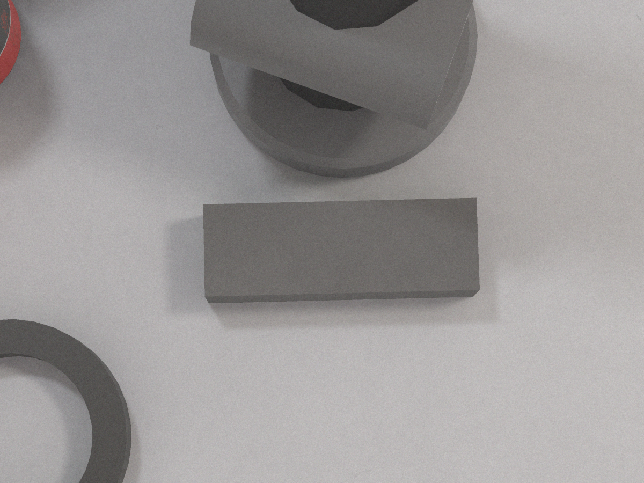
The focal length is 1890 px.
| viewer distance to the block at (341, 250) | 85cm |
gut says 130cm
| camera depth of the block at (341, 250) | 85cm |
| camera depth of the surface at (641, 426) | 87cm |
